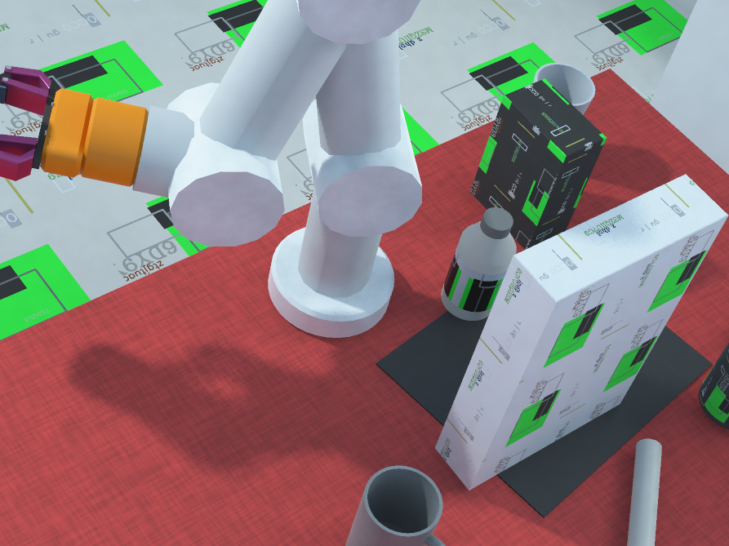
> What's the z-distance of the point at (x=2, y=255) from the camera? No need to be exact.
224cm
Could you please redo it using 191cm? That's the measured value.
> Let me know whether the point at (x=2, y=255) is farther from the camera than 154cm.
Yes
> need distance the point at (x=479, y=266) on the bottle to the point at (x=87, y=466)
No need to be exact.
36cm
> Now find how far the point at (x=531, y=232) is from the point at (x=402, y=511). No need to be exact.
33cm
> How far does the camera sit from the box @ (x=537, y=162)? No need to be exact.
119cm
